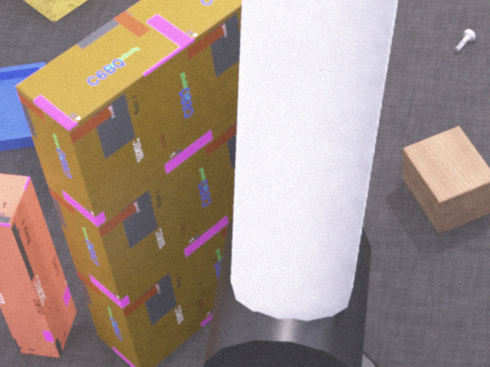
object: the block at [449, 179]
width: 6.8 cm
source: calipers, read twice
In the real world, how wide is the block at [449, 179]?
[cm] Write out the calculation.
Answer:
Actual size ≈ 6.8 cm (as stated)
Answer: 6.8 cm
